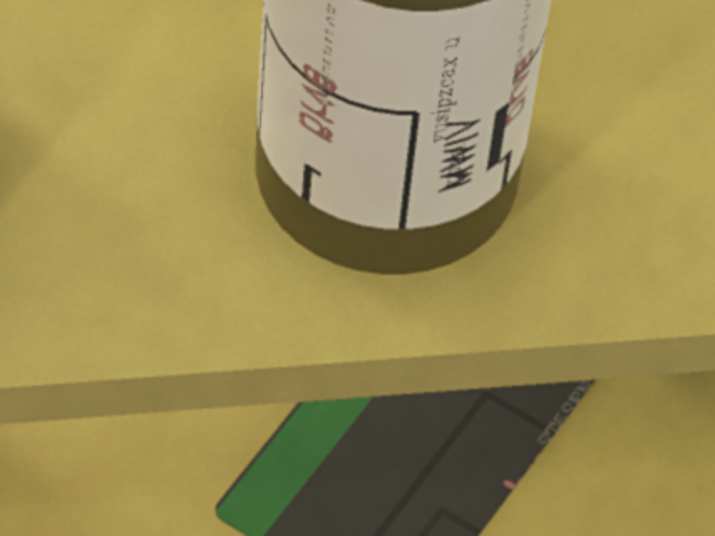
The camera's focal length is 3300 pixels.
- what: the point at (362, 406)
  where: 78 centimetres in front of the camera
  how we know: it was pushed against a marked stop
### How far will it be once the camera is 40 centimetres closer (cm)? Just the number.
38

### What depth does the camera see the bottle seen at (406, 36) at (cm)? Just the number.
55.5

